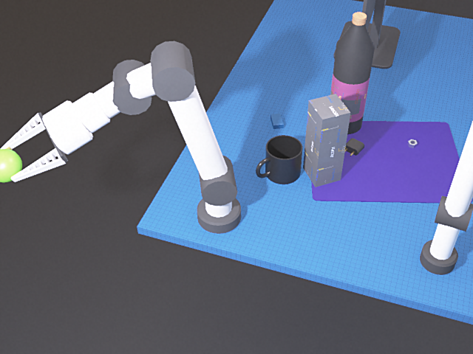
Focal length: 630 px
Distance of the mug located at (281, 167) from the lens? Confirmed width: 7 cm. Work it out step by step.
Actual span = 7.0 cm (as stated)
Edges: (265, 153), (301, 166)
Apparent span = sqrt((301 - 265)^2 + (166 - 153)^2) = 38 px
Distance from the camera = focal length * actual span / apparent span = 630 * 7.0 / 38 = 116.1 cm
